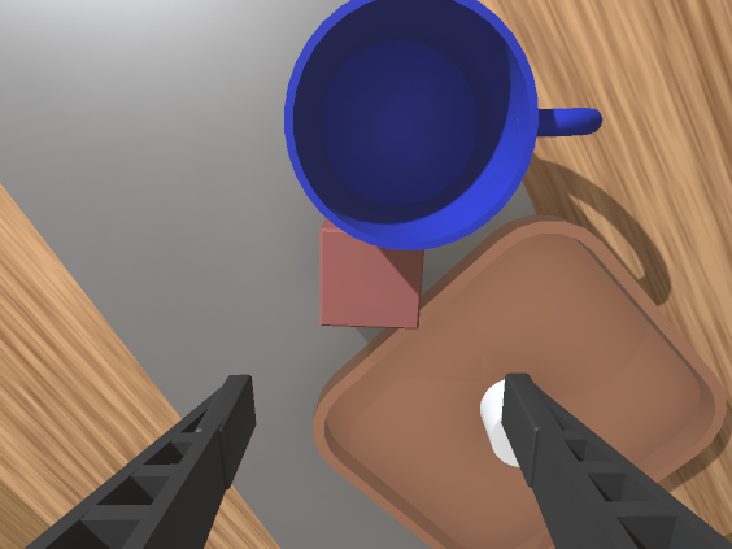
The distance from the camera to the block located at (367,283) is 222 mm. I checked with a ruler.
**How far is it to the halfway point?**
111 mm

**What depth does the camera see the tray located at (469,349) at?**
276 mm

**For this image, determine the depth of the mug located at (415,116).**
235 mm

